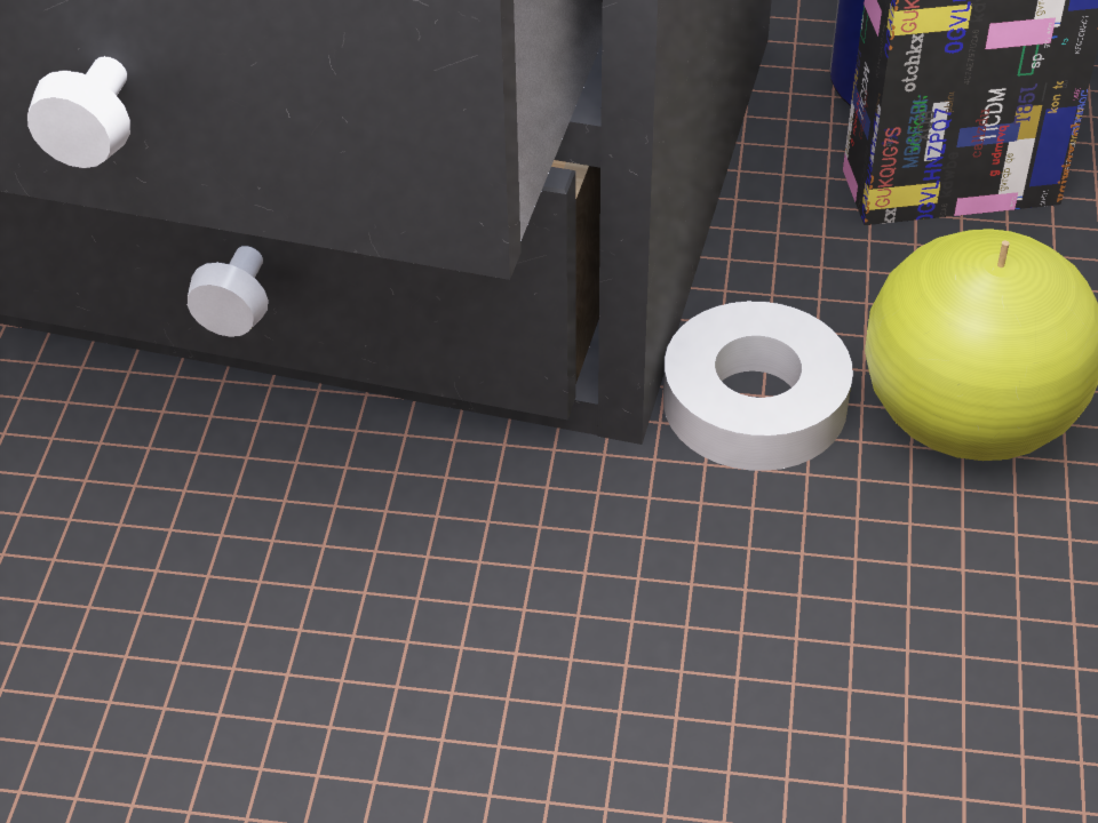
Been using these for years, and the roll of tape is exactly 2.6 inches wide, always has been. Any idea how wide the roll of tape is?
2.6 inches.
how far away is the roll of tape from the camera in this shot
Approximately 27.3 inches.
